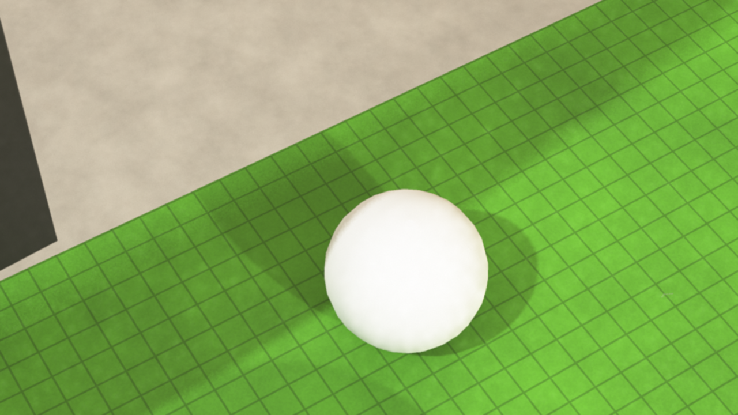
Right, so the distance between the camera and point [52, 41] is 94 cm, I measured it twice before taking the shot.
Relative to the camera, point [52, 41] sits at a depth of 94 cm.
